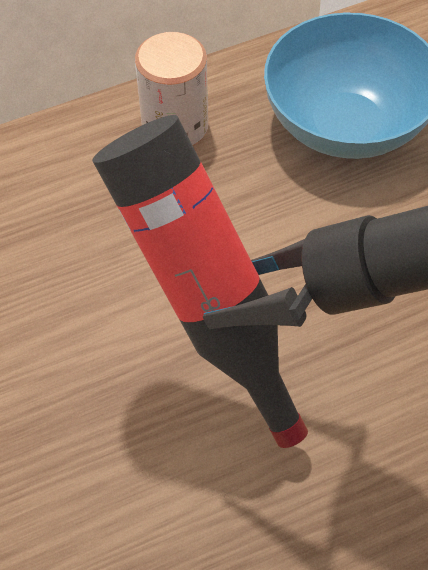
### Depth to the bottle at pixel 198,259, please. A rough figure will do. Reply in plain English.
The depth is 81 cm.

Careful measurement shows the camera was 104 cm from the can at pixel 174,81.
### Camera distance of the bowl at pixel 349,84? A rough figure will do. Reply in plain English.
117 cm from the camera.

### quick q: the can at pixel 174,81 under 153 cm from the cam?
Yep

